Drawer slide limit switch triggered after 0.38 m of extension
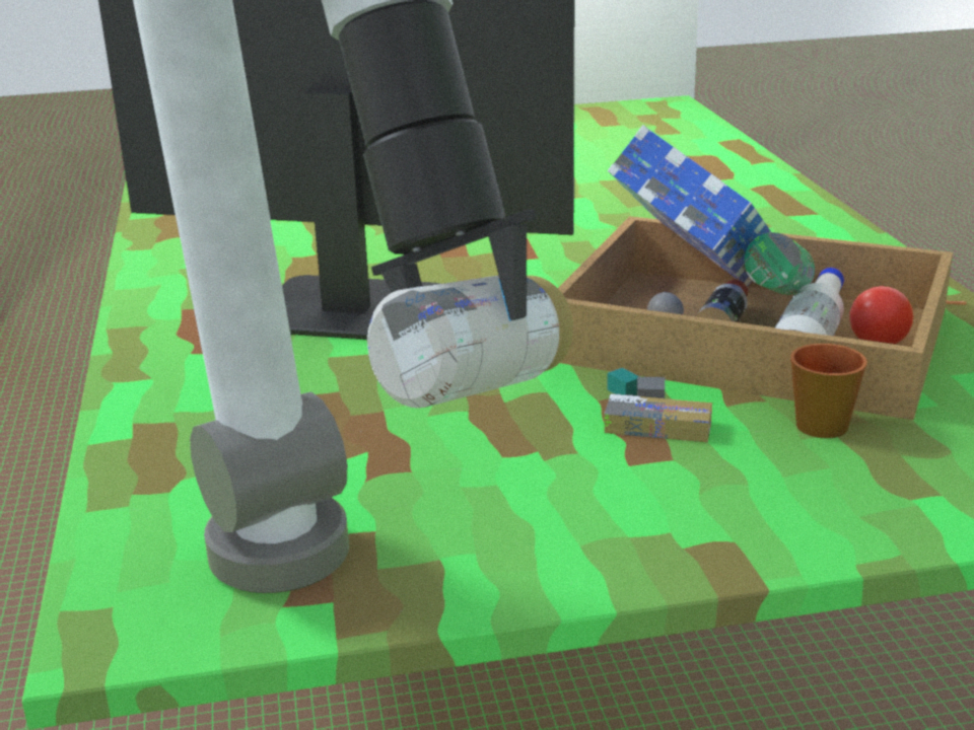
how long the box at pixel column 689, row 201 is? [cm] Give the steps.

Depth ≈ 143.5 cm
Edges: (623, 150), (749, 245)
Apparent size = √((749 - 623)² + (245 - 150)²) = 158 px
Focal length ≈ 1270 px
Actual size = depth × apparent size / focal length = 143.5 × 158 / 1270 = 17.9 cm
